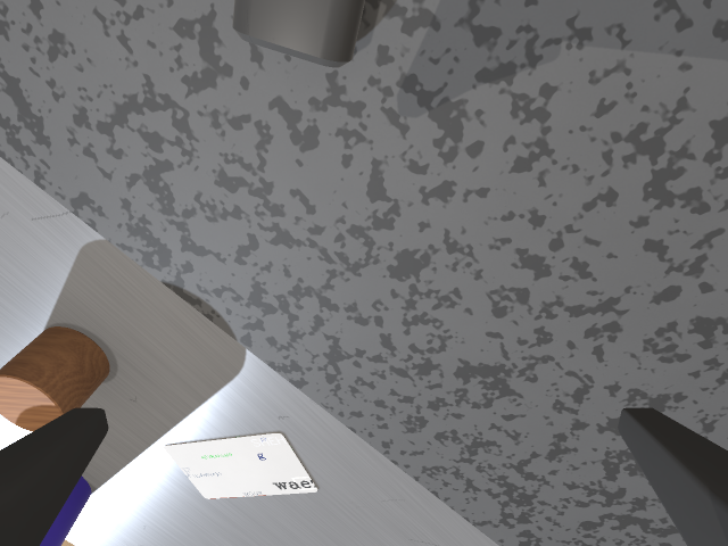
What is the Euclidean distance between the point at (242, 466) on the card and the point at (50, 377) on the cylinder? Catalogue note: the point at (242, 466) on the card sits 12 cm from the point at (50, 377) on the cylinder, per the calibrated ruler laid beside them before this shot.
12 cm
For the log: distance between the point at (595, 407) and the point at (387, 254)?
11.9 cm
